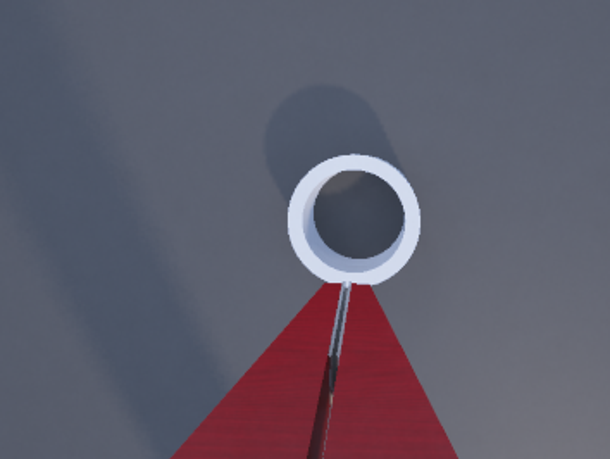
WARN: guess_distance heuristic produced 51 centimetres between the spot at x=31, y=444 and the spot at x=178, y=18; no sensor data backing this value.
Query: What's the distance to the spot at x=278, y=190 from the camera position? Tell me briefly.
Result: The z-distance from the camera to the spot at x=278, y=190 is 41.5 centimetres.
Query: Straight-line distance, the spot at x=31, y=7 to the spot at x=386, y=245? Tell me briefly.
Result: As the crow flies, the spot at x=31, y=7 to the spot at x=386, y=245 is 36 centimetres.
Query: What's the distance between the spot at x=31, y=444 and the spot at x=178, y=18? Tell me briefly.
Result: Measured point to point, the spot at x=31, y=444 and the spot at x=178, y=18 are 39.2 centimetres apart.
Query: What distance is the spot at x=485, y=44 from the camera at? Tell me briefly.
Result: Relative to the camera, the spot at x=485, y=44 sits at a depth of 36.5 centimetres.
